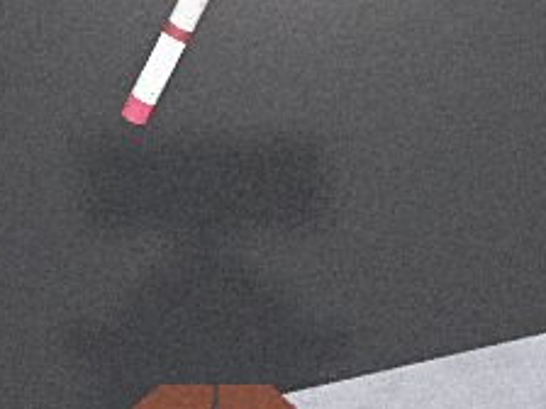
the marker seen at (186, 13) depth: 37 centimeters
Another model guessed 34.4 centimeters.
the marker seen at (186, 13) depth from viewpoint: 37 centimeters
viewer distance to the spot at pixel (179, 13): 37.1 centimeters
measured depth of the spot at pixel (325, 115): 40 centimeters
